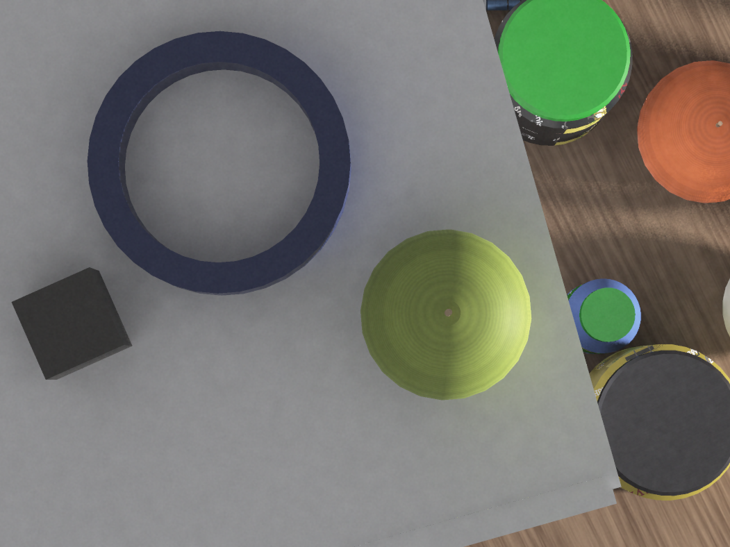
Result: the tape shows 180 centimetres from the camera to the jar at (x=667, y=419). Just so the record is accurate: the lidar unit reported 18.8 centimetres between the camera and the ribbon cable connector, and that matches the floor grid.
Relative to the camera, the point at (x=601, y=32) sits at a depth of 179.8 centimetres.
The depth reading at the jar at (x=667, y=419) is 180 centimetres.
